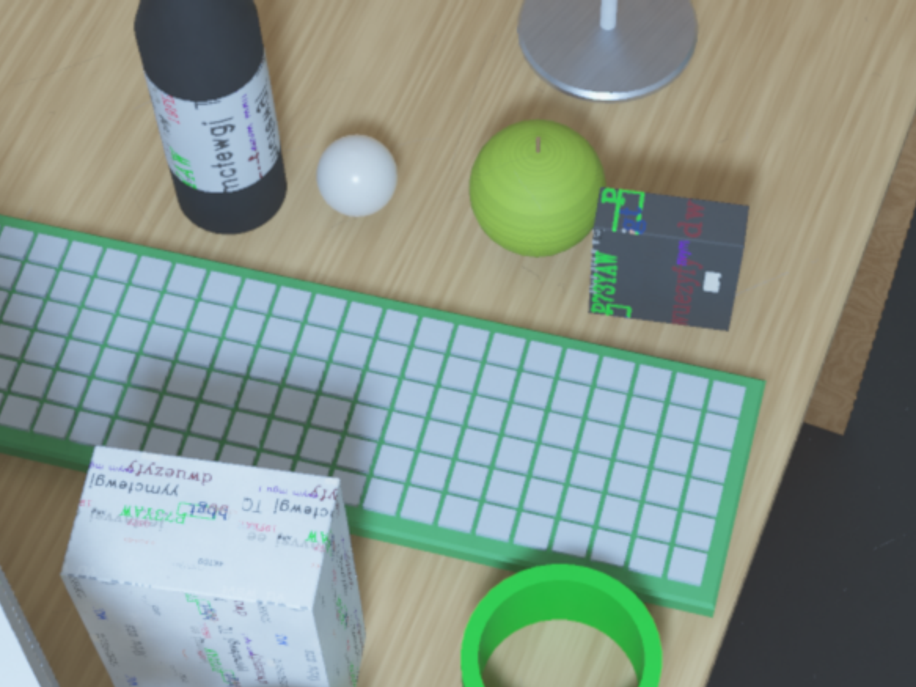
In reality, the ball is 4.1 cm wide.
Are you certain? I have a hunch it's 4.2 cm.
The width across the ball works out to 4.1 cm.
